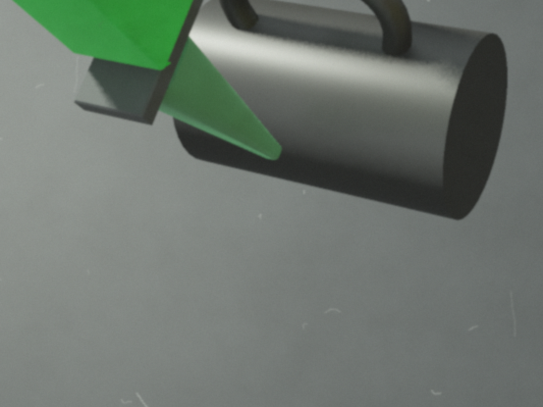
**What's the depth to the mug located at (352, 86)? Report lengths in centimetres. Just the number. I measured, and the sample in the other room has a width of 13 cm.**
34

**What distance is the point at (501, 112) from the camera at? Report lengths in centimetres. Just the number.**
37.7

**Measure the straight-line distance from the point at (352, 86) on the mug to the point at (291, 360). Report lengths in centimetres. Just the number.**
29.3

